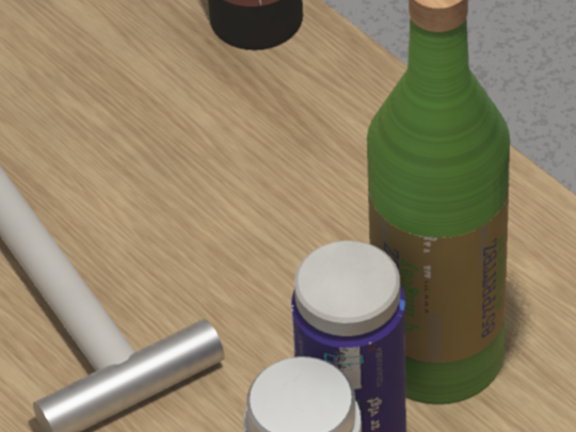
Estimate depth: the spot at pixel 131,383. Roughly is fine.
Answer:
5 ft.
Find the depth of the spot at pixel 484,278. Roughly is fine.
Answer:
5 ft.
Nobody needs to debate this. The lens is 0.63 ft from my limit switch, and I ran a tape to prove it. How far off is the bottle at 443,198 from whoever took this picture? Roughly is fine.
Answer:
5 ft.
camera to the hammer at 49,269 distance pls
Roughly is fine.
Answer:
6 ft.
